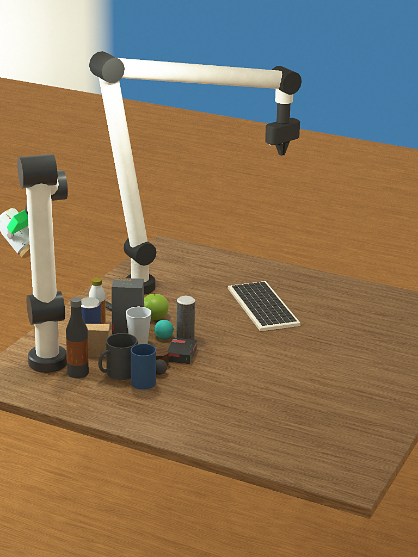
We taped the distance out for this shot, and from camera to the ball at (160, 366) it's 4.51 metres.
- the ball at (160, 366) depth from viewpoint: 4.51 metres.
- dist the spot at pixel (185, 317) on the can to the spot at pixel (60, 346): 0.48 metres.
